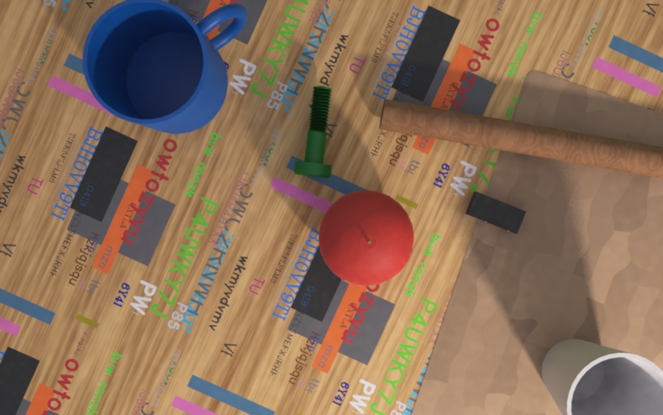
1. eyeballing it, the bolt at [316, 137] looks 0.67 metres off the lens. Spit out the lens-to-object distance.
About 0.548 metres from the camera.
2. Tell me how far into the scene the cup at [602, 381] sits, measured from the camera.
Looks like 0.575 metres.
